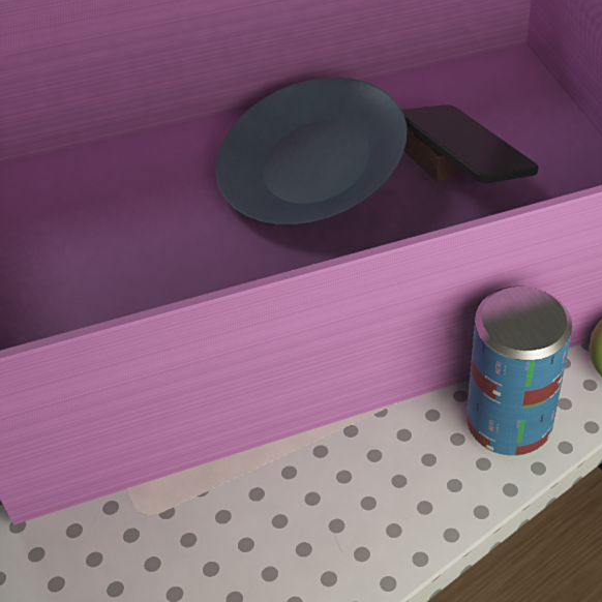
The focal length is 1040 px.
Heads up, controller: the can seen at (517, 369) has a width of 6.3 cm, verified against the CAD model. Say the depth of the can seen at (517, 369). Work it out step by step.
Actual size ≈ 6.3 cm (from the question)
Edges: (471, 366), (562, 375)
Size in pixels = √((562 − 471)² + (375 − 366)²) = 91 px
Depth = focal length × actual size ÷ size in pixels = 1040 × 6.3 ÷ 91 = 72.0 cm
